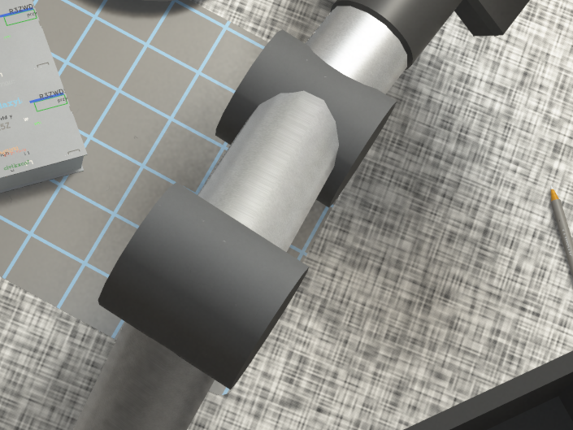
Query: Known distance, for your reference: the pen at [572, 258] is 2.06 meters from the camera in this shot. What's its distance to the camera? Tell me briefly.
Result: 2.06 meters.
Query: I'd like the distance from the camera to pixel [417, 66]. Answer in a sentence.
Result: It's 2.12 meters away.
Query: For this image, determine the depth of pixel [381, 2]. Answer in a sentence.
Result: It's 1.76 meters away.
